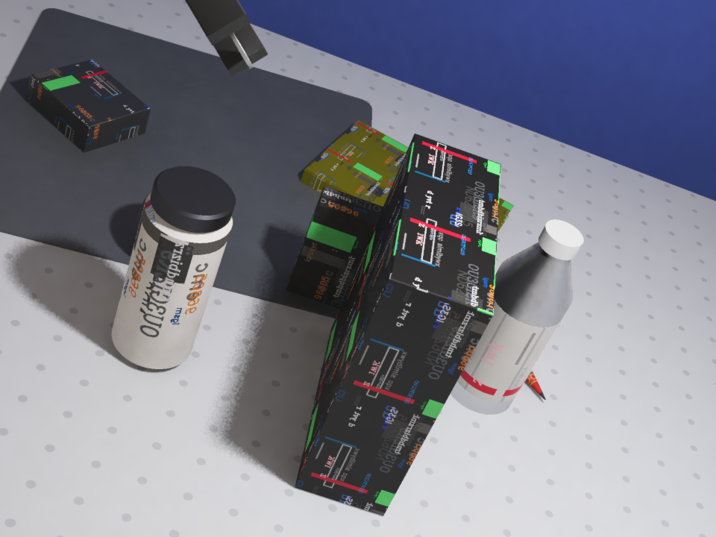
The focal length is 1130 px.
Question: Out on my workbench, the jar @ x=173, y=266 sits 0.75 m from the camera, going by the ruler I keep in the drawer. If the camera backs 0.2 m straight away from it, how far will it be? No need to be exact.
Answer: 0.95 m

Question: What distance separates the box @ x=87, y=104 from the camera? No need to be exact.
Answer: Approx. 0.98 m

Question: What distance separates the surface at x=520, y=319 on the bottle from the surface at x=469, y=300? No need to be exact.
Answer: Approx. 0.18 m

